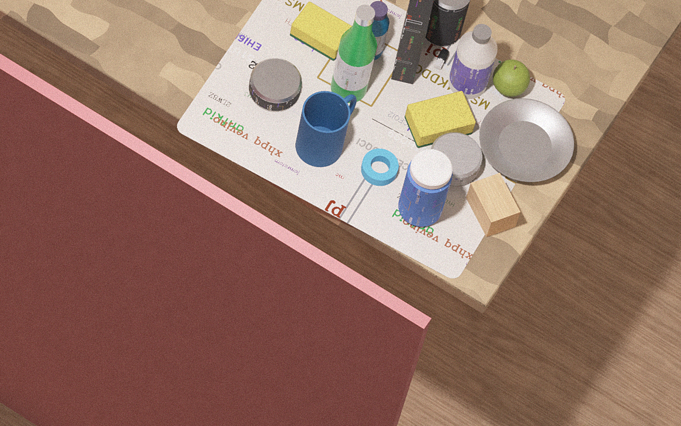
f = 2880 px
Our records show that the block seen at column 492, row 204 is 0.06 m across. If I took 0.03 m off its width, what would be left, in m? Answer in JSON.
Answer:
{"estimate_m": 0.03}
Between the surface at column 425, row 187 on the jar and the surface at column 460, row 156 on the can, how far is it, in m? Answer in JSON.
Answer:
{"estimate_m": 0.14}
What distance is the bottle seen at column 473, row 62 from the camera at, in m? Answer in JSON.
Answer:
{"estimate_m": 4.14}
